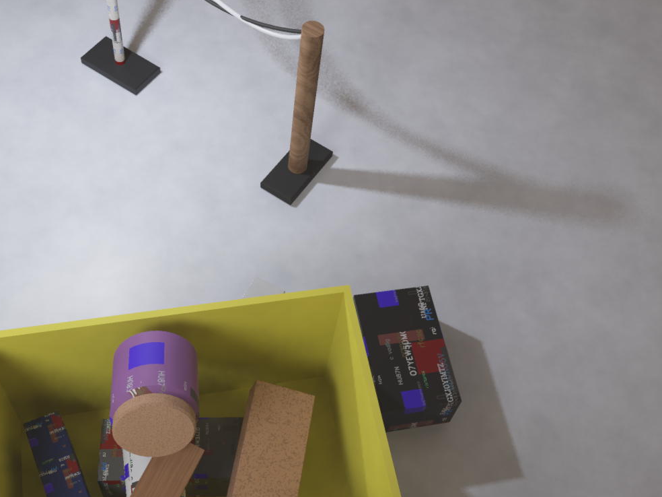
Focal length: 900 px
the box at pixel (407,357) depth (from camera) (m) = 1.08
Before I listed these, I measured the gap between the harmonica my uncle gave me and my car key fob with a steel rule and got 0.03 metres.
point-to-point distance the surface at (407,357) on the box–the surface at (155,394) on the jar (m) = 0.36
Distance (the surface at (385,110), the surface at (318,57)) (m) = 0.31
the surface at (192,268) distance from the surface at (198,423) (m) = 0.25
